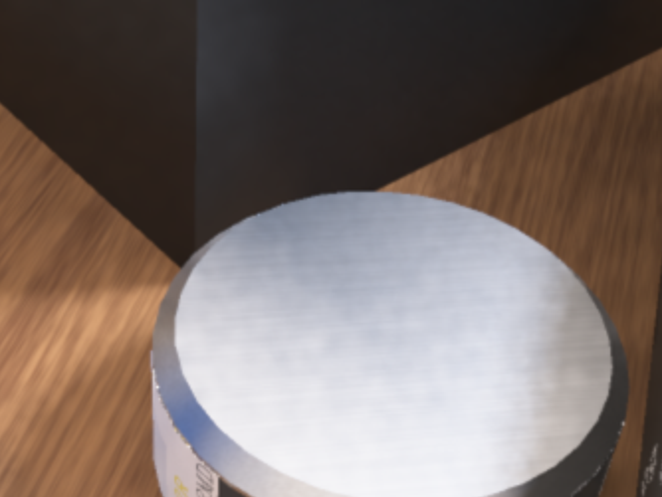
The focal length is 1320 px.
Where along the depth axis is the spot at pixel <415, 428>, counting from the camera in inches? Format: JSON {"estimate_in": 8.5}
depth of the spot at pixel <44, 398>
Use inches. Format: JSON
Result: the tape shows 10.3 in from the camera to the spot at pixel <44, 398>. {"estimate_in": 10.3}
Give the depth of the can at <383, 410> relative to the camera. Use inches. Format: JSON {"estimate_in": 8.6}
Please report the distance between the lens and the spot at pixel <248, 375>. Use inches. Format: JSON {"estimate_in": 8.8}
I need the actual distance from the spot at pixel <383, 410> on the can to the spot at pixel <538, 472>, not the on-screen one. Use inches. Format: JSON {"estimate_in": 1.1}
